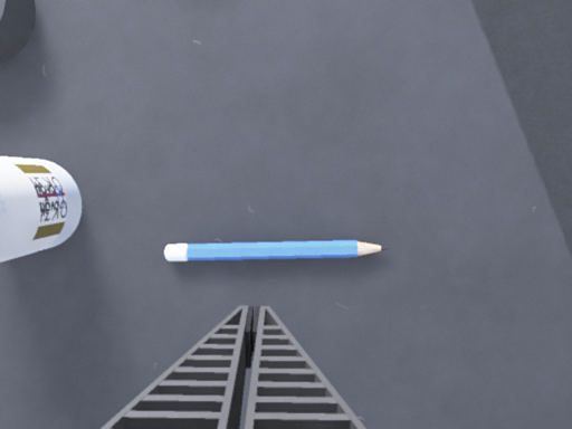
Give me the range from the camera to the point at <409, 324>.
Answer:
Close to 0.23 m.
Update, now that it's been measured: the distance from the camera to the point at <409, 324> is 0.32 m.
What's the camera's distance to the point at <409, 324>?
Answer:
From what you told me, 0.32 m.
